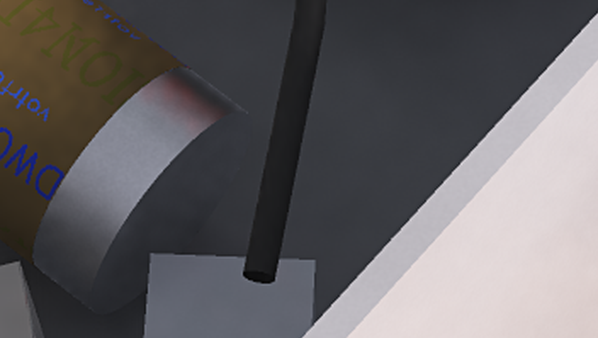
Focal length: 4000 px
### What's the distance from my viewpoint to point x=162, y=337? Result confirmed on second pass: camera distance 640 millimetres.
640 millimetres

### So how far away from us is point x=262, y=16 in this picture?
706 millimetres

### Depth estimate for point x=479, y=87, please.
698 millimetres

